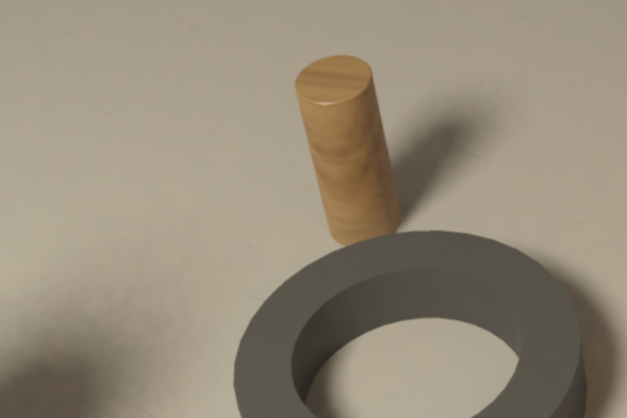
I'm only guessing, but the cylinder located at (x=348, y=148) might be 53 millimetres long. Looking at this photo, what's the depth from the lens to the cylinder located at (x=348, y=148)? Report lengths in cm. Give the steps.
True span ≈ 7.0 cm
Edges: (327, 56), (371, 237)
Span in the image = sqrt((371 - 327)^2 + (237 - 56)^2) = 186 px
Focal length ≈ 1870 px
Depth = focal length * true span / span in the image = 1870 * 7.0 / 186 = 70.4 cm
